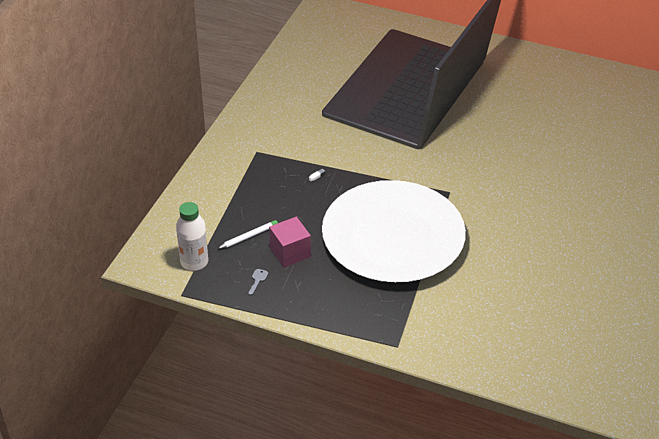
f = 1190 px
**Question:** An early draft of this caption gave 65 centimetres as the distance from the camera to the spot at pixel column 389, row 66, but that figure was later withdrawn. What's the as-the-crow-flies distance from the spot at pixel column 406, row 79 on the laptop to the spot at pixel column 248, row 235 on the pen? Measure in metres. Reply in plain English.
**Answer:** The distance is about 0.51 m.

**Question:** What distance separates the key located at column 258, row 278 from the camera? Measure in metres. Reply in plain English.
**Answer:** Roughly 1.94 m.

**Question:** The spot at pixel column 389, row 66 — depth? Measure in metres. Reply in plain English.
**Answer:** 2.33 m.

